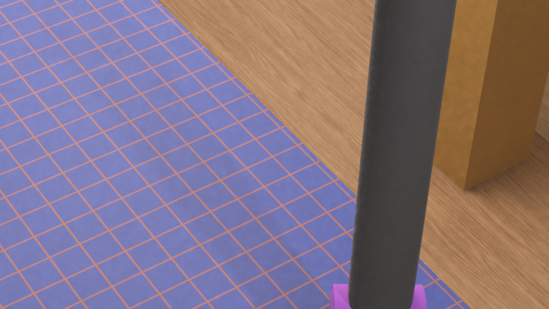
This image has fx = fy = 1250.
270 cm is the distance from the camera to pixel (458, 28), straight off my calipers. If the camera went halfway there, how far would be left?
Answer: That comes to 135 cm.
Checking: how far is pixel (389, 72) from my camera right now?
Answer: The depth is 104.5 cm.
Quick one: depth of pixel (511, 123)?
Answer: The depth is 287 cm.
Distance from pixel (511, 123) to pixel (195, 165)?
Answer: It comes to 137.8 cm.
